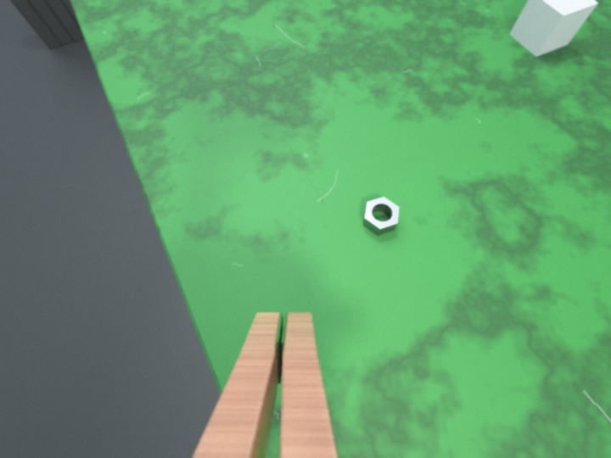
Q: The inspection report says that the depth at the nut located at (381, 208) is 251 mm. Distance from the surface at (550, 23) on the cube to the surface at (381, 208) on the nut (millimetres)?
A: 257
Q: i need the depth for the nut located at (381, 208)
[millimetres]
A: 251
